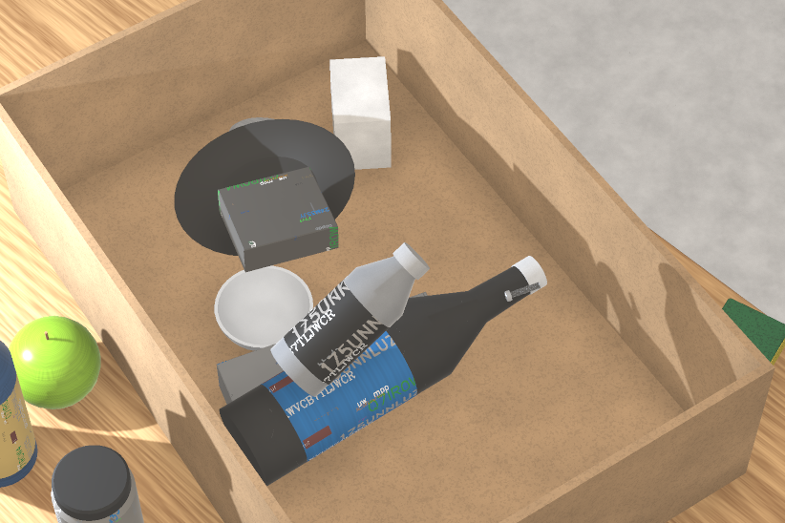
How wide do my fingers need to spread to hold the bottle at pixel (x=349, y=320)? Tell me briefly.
About 0.05 m.
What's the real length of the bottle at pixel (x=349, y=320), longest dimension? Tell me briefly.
0.14 m, roughly.
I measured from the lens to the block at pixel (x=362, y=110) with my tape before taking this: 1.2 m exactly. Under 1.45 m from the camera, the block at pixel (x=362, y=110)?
Yes.
